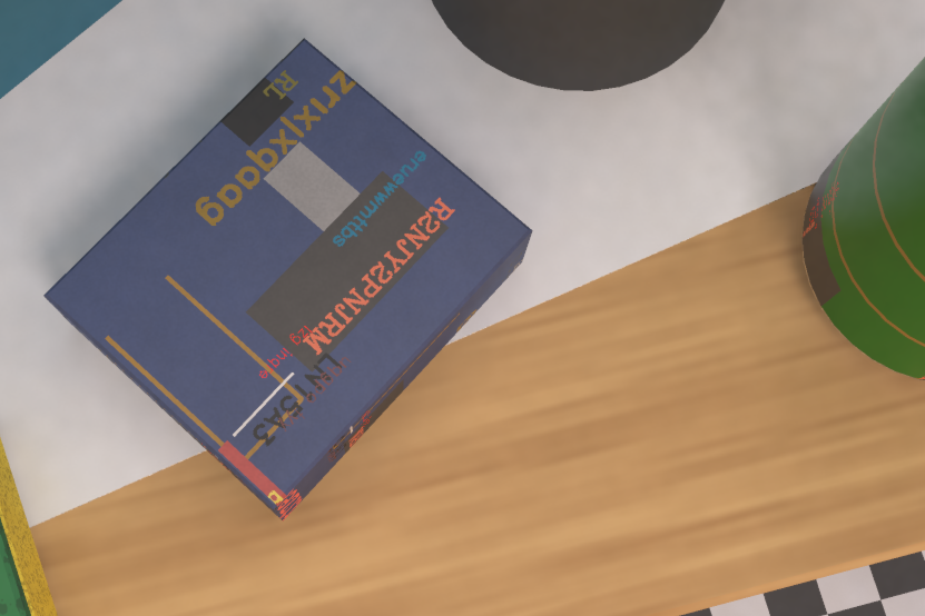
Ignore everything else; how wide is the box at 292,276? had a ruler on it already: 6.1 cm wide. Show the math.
Actual span = 6.1 cm (from the question)
So the width is 6.1 cm.
